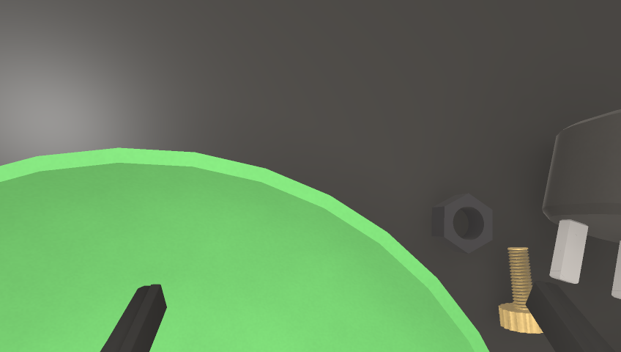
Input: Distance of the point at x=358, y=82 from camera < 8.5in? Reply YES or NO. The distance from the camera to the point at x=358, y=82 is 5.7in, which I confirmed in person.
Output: YES.
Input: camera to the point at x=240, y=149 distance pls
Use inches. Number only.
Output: 5.3
